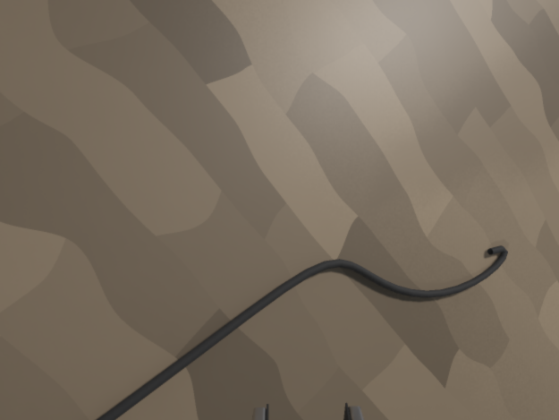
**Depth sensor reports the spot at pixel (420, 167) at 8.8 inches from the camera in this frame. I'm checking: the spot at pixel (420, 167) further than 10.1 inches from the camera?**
nope

